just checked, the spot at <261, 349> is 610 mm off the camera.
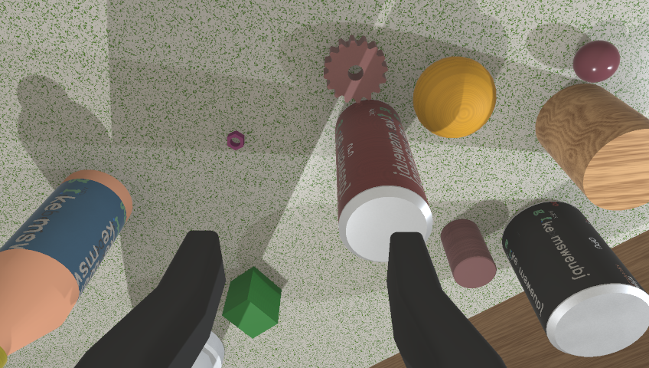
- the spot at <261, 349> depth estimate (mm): 610
